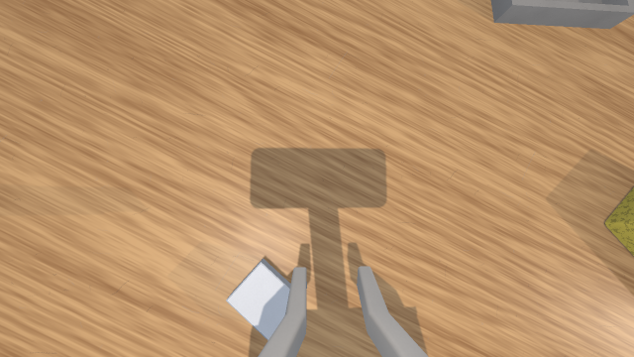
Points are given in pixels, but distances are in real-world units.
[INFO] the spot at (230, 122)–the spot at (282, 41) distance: 8.1cm.
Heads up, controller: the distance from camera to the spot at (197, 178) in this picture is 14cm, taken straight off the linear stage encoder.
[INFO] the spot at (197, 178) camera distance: 14cm.
